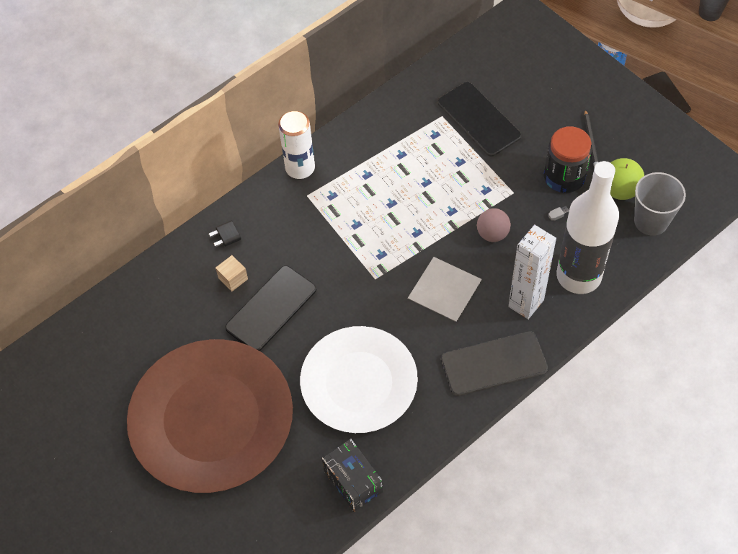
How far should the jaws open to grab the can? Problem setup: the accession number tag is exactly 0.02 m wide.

Around 0.05 m, I'd say.

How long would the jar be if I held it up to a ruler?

0.12 m, roughly.

